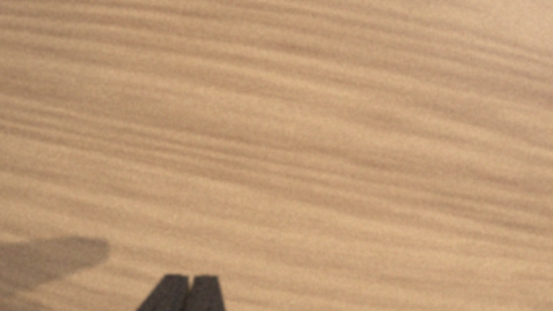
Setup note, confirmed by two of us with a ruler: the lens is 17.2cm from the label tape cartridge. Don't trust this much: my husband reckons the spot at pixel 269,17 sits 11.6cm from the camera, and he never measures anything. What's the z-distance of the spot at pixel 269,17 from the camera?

13.2cm

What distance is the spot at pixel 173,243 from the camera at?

15.7cm

